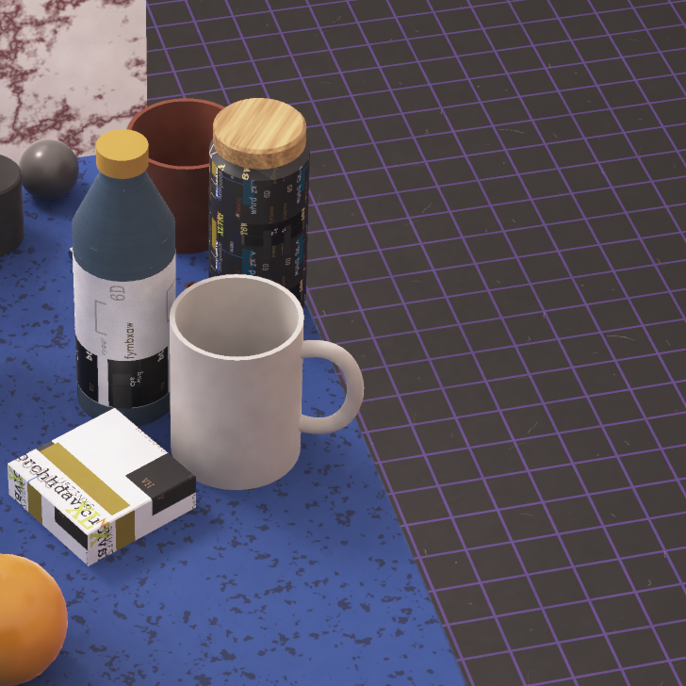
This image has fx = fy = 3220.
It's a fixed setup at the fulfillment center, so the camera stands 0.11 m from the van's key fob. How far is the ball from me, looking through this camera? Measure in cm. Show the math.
Actual span ≈ 3.7 cm
Opposite edges: (21, 169), (78, 169)
Apparent span = 78 − 21 = 57 px
Distance from the camera = focal length × actual span / apparent span = 3220 × 3.7 / 57 = 209.0 cm
